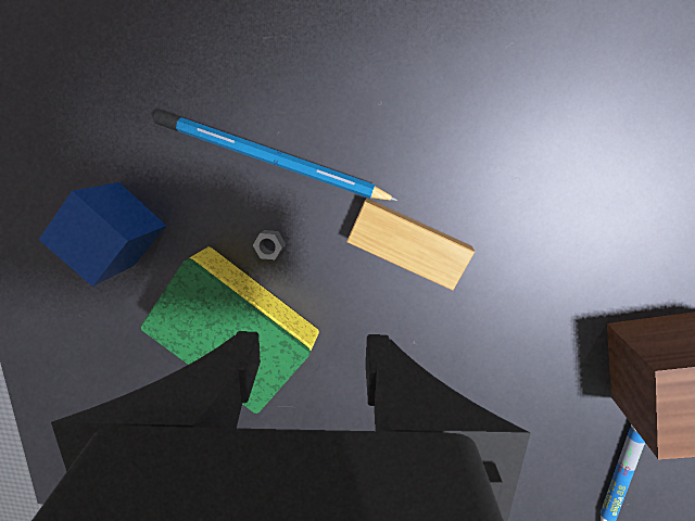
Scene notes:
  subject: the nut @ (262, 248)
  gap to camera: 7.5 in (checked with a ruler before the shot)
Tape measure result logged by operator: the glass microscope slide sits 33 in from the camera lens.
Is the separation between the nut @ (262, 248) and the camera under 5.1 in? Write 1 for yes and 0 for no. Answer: 0
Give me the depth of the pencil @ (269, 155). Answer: 6.9 in
